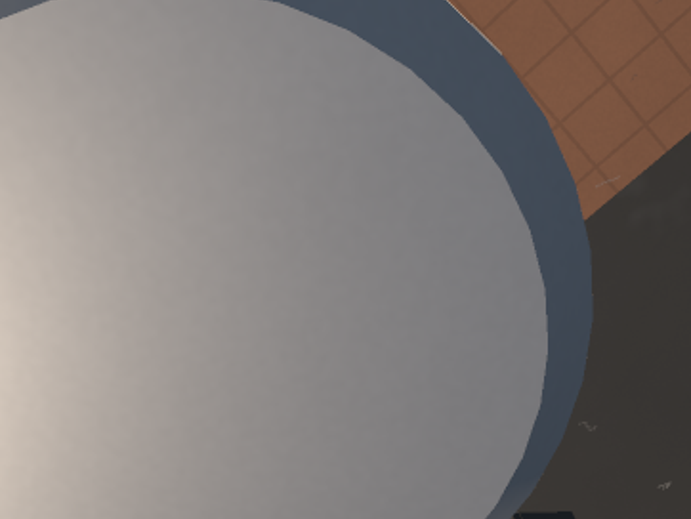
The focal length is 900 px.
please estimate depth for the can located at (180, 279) 5.2 cm.
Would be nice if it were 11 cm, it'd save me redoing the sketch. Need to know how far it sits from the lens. 5.2 cm.
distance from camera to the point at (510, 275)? 5.4 cm.
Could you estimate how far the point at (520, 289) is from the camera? 5.4 cm.
